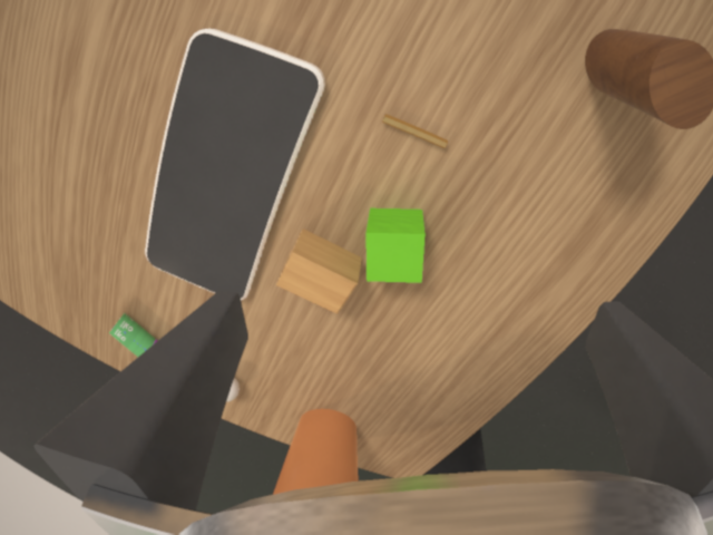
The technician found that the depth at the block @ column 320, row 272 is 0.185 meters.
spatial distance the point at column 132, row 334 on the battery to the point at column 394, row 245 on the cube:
0.177 meters.
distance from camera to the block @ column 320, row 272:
0.185 meters.
